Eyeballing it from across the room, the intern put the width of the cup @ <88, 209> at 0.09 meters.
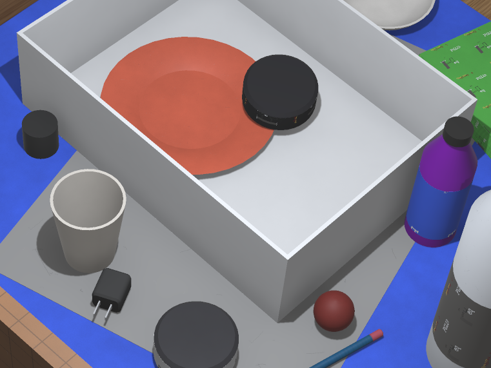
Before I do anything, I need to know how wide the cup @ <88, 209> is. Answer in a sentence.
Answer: The width across the cup @ <88, 209> works out to 0.07 meters.
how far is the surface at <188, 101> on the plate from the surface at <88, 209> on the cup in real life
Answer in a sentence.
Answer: Going straight from the surface at <88, 209> on the cup to the surface at <188, 101> on the plate covers 0.21 meters.
